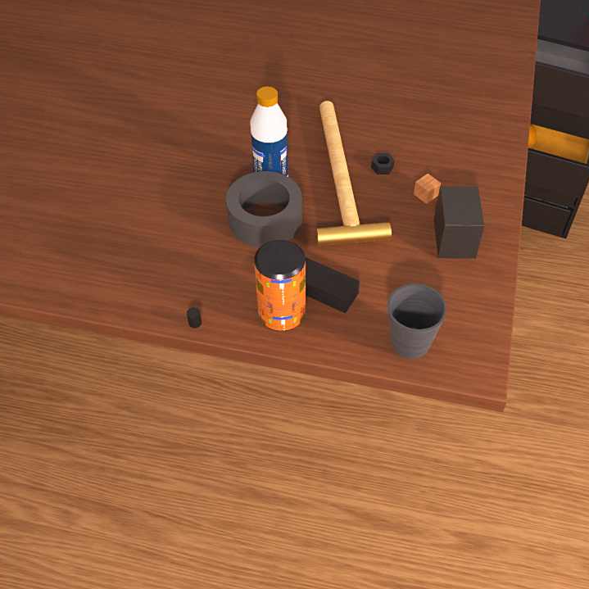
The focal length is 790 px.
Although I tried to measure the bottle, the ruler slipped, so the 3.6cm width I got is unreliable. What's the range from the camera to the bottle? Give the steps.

True size ≈ 5.2 cm
Edges: (250, 133), (286, 131)
Size in pixels = √((286 − 250)² + (133 − 131)²) = 36 px
Depth = focal length × true size ÷ size in pixels = 790 × 5.2 ÷ 36 = 114.1 cm
